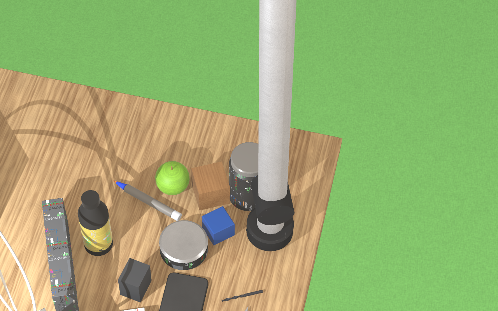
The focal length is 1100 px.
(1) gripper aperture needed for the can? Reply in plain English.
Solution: Something like 0.08 m.
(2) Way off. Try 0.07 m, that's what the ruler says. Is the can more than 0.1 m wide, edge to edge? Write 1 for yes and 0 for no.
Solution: 0
